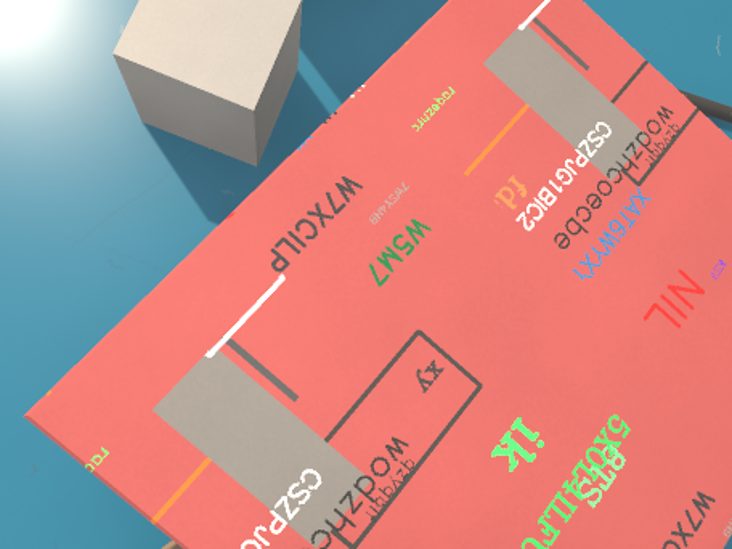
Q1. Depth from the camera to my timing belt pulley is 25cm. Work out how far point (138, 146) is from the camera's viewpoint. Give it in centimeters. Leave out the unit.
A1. 20.4

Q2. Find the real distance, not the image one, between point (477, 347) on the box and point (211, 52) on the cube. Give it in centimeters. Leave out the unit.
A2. 10.6

